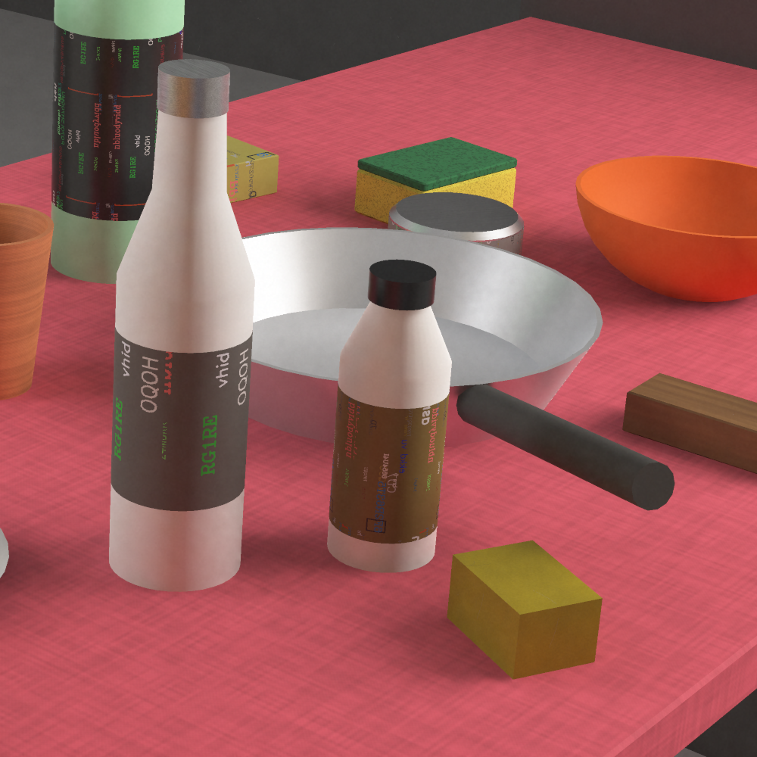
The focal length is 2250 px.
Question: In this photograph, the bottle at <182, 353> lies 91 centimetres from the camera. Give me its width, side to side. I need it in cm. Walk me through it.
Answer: Depth ≈ 91.0 cm (your figure)
Edge pixels: (115, 322), (252, 328)
Apparent size = √((252 - 115)² + (328 - 322)²) = 137 px
Real size = depth × apparent size / focal length = 91.0 × 137 / 2250 = 5.5 cm
